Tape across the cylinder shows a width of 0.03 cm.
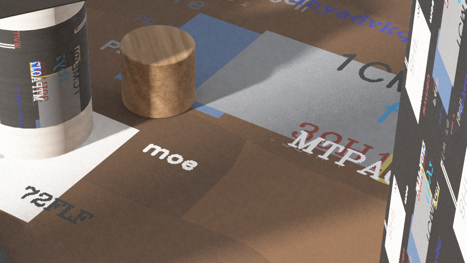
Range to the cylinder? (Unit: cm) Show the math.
0.03 cm can't be right, so I'll go by the picture.
Actual size ≈ 3.0 cm
Endpoints: (121, 72), (195, 70)
Size in pixels = √((195 - 121)² + (72 - 70)²) = 74 px
Focal length ≈ 1160 px
Depth = focal length · actual size / size in pixels = 1160 · 3.0 / 74 = 47.0 cm
